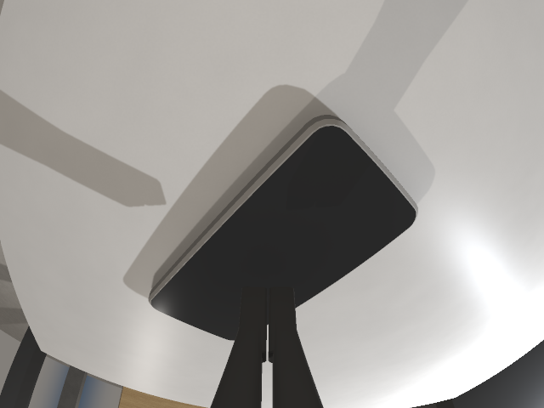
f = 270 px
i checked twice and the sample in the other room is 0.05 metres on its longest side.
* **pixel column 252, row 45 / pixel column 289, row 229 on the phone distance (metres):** 0.07
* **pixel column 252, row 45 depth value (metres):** 0.08
